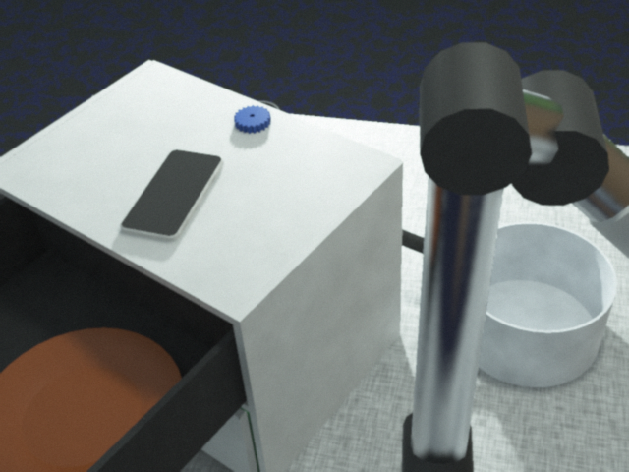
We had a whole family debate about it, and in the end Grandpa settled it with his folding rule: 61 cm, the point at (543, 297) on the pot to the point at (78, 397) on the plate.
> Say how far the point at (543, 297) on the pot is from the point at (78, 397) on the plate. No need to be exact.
That's given as 61 cm.
